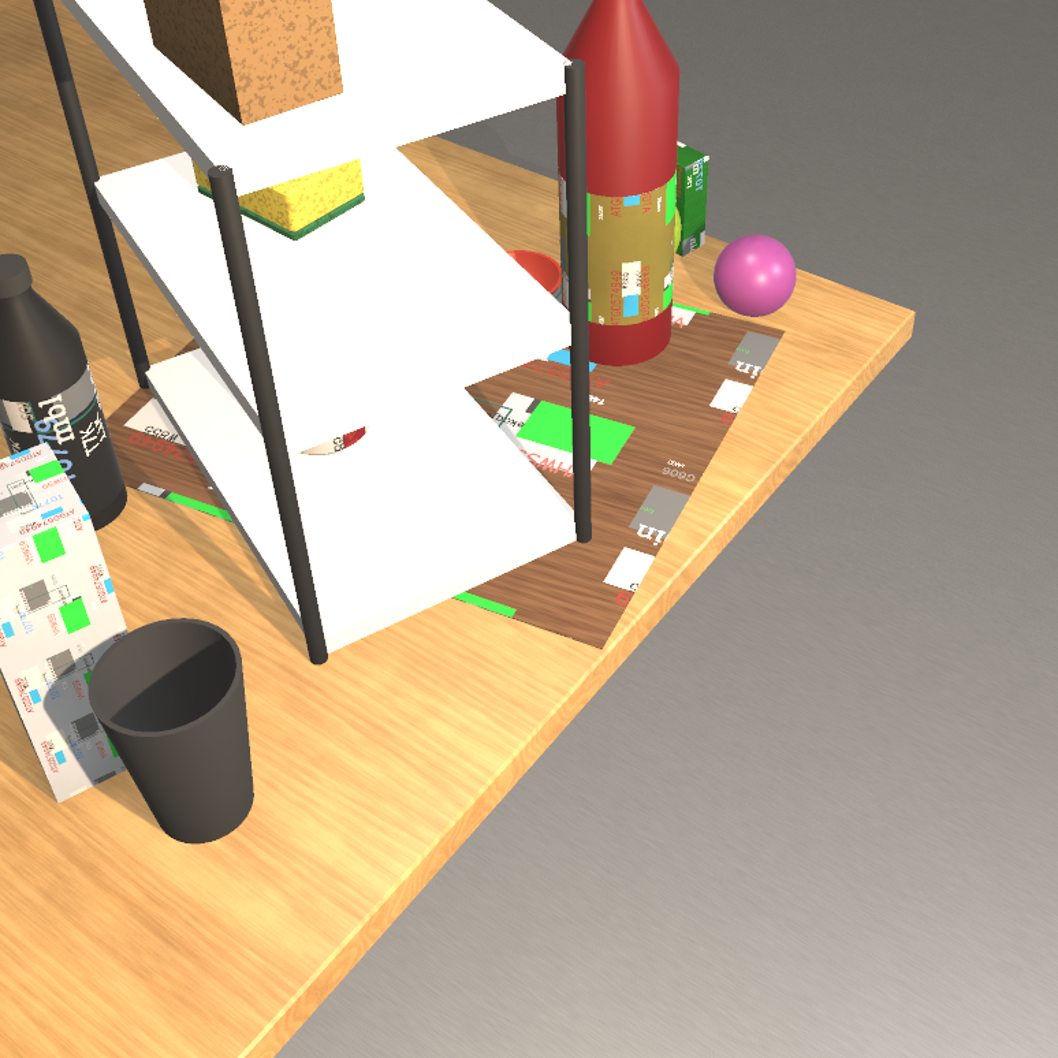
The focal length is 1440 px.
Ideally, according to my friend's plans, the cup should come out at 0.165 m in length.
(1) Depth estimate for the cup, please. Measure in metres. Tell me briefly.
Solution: 0.811 m.
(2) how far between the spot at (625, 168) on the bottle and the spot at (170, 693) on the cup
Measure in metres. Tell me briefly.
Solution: Approximately 0.471 m.
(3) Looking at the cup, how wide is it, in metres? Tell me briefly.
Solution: It's about 0.07 m across.
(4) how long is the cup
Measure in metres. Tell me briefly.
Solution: Roughly 0.127 m at its longest.
